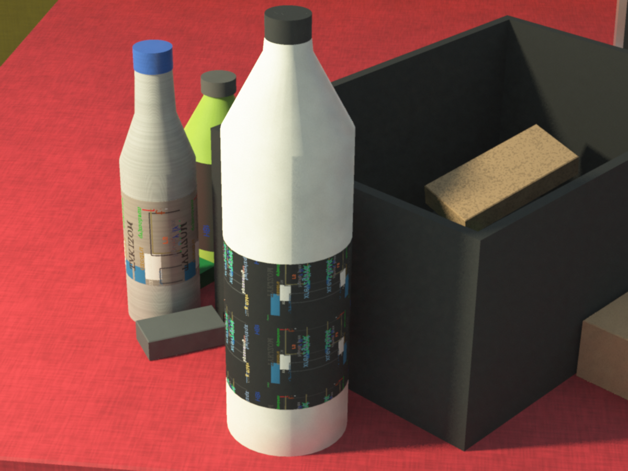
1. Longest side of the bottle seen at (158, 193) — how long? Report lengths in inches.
I'd say 9 in.
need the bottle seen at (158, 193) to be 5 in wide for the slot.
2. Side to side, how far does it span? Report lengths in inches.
Around 2 in, I'd say.
